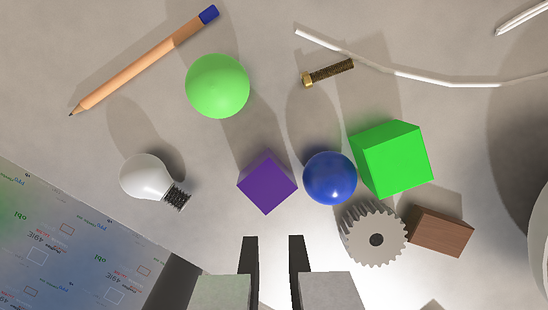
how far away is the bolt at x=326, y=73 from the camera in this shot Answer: 21.8 cm
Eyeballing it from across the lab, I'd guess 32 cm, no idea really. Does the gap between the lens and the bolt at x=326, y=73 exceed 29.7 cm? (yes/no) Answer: no
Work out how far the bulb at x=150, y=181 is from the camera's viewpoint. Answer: 21.3 cm
